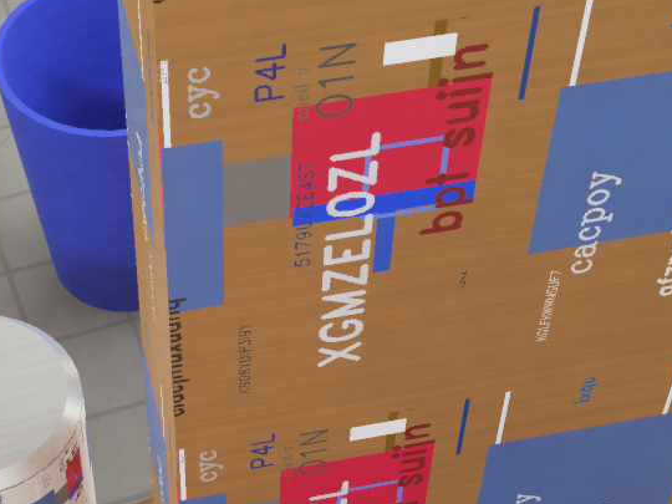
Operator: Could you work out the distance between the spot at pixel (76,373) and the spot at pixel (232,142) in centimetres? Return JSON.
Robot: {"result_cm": 18}
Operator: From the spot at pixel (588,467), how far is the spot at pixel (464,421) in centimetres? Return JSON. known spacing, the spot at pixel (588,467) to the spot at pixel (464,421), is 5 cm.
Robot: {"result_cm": 5}
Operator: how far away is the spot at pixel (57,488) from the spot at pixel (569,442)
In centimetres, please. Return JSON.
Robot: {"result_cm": 14}
